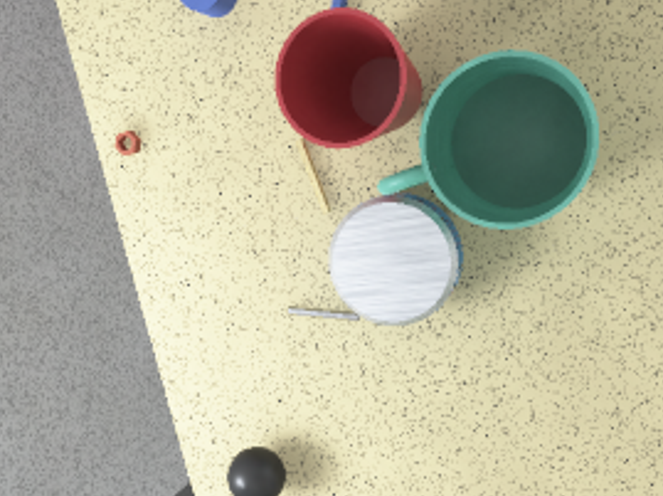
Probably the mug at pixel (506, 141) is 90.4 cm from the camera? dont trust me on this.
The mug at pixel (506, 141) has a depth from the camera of 50.8 cm.
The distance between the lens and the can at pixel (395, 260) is 50.5 cm.
